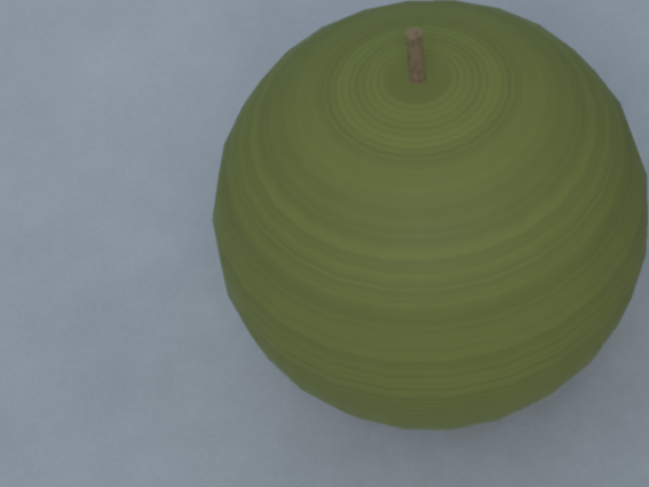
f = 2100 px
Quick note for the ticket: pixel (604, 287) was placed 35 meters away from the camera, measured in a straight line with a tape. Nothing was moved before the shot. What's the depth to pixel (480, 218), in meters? About 0.318 meters
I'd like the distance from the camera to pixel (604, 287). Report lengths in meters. 35 meters can't be right. It looks like about 0.331 meters.
